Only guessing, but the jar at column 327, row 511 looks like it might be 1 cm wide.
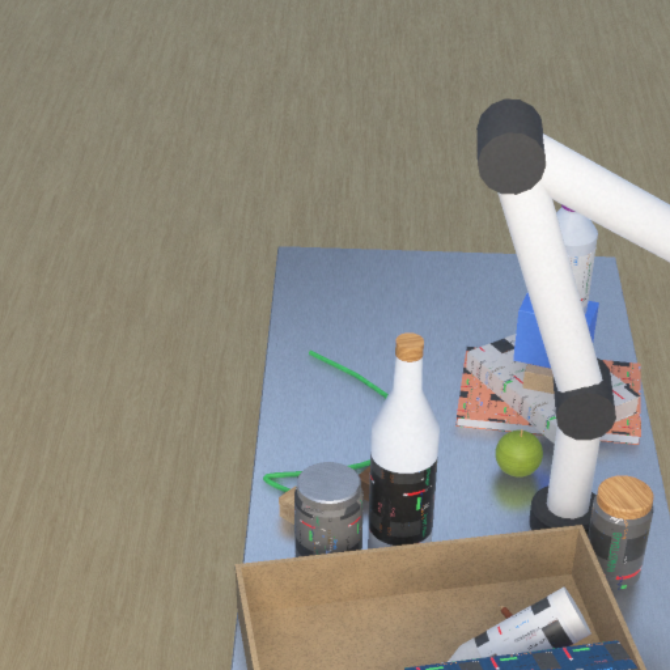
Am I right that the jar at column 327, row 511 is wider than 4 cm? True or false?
true
